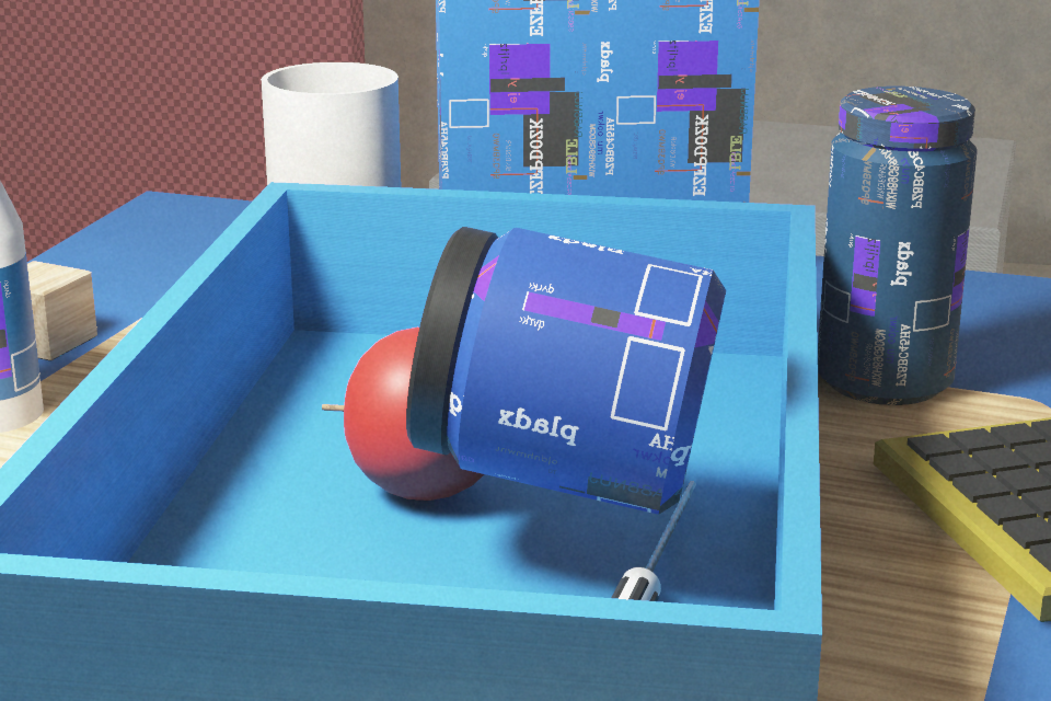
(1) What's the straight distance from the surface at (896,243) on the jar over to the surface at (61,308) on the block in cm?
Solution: 38.9
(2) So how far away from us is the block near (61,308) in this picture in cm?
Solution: 84.6
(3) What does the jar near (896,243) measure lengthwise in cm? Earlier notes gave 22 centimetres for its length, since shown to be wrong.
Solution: 14
